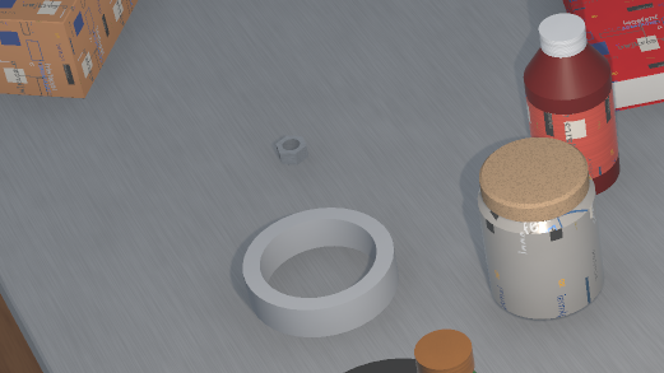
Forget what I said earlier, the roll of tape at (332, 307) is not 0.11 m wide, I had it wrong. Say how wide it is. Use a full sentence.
The roll of tape at (332, 307) measures 0.1 m across.
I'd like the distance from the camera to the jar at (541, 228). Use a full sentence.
The depth at the jar at (541, 228) is 1.47 m.
